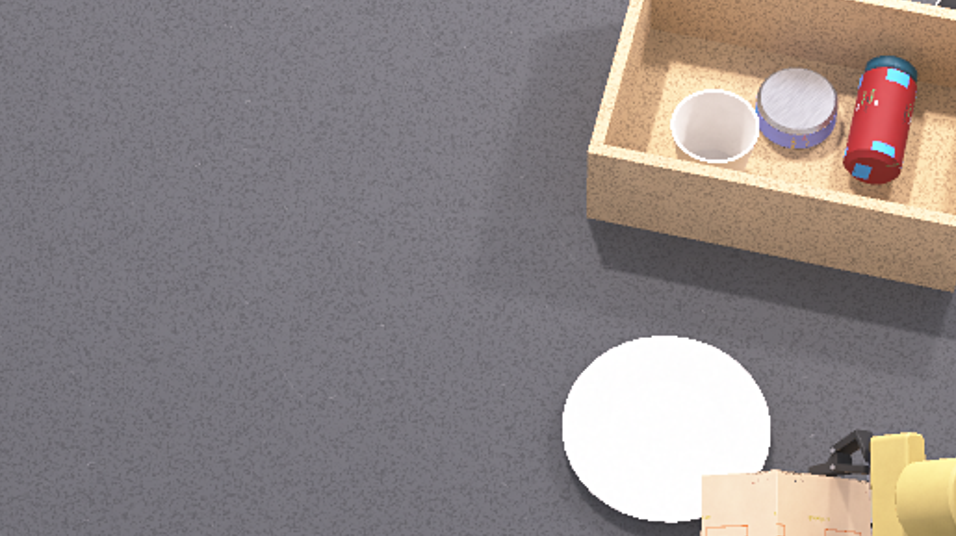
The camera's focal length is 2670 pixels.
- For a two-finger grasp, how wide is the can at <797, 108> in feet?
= 0.3
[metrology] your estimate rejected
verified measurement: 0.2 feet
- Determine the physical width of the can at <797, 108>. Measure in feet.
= 0.2
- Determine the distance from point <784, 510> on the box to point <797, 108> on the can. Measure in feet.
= 1.3
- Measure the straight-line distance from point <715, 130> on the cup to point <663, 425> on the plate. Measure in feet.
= 0.8
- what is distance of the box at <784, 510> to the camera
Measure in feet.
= 5.7
